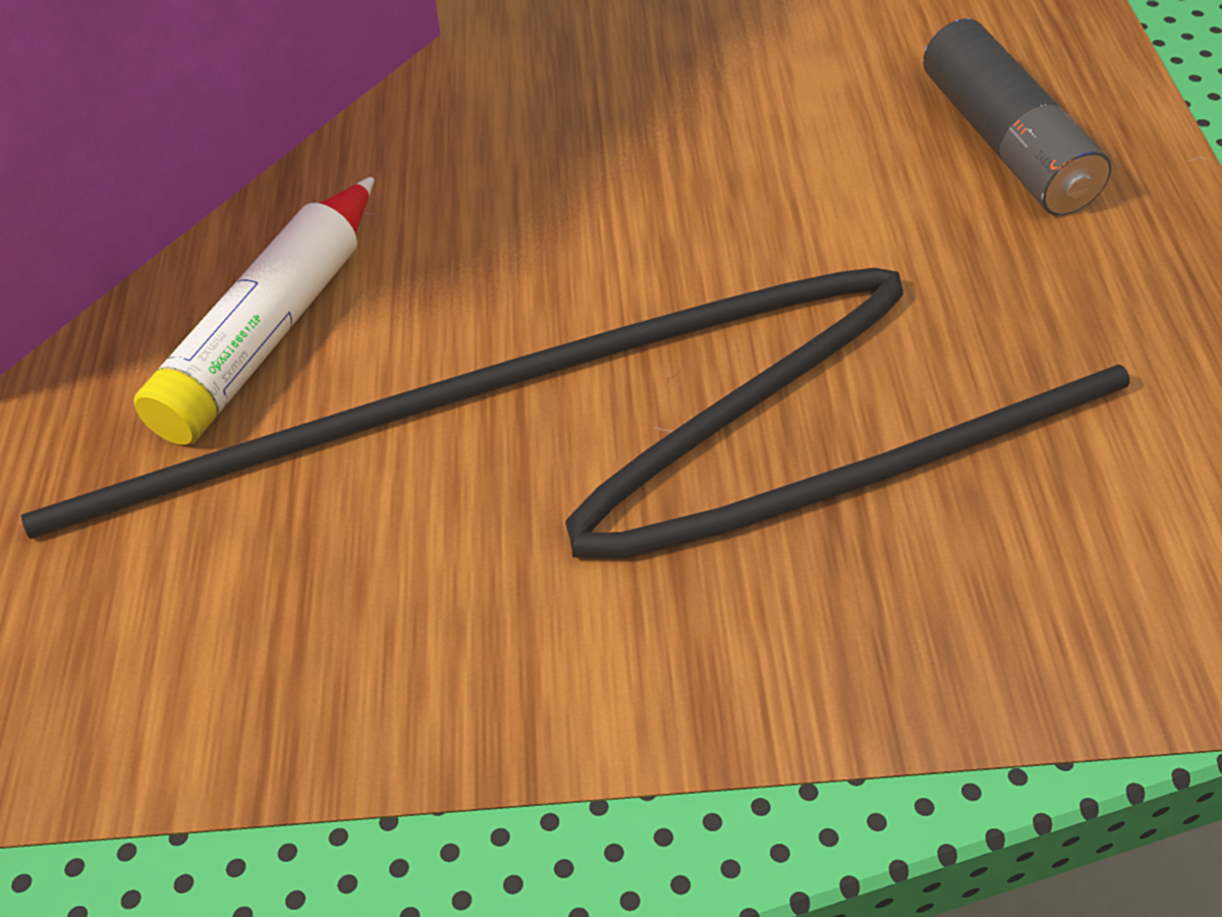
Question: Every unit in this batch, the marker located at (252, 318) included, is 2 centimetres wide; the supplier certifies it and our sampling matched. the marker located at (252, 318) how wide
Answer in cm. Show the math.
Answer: Actual size ≈ 2.0 cm (as stated)
Answer: 2.0 cm
